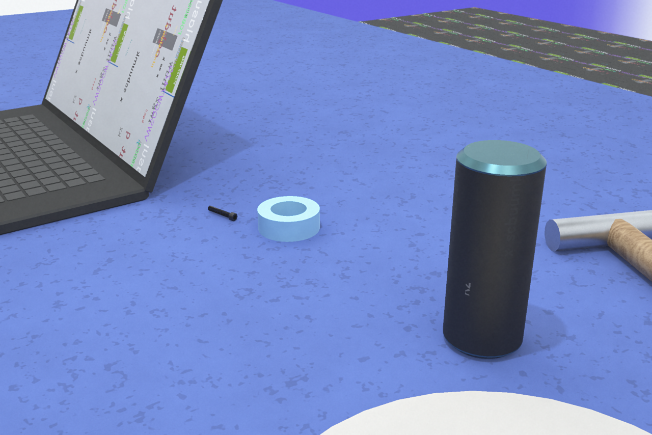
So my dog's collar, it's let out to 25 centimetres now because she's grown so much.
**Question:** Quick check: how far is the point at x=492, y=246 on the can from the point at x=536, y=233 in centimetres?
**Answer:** 3.2 cm.

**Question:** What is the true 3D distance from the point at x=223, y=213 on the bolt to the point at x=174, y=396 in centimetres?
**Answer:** 25.4 cm.

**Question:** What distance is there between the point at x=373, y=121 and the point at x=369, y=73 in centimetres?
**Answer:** 25.4 cm.

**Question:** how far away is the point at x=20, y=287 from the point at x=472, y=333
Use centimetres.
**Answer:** 34 cm.

